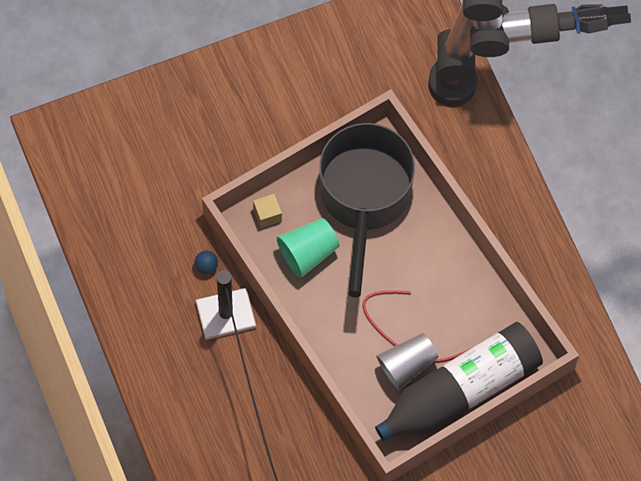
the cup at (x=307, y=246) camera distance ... 4.88 meters
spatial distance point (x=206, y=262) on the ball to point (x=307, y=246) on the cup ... 0.18 meters
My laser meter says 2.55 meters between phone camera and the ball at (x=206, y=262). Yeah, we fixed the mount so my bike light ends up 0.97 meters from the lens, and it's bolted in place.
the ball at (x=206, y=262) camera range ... 2.55 meters
